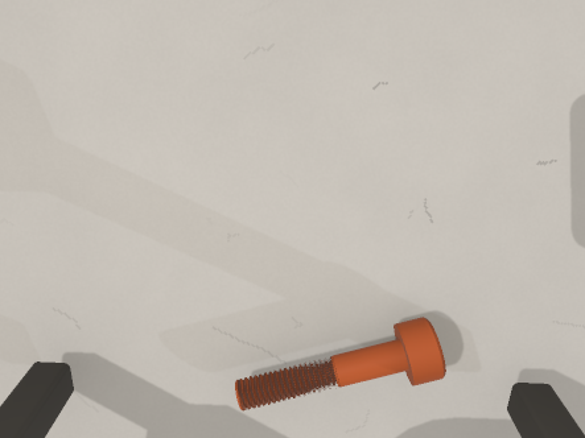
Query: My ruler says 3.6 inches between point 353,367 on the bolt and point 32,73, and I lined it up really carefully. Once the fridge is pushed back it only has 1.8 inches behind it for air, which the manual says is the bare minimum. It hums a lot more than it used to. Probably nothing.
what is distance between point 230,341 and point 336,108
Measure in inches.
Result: 2.2 inches
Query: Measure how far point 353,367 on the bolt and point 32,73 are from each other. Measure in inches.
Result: 3.6 inches
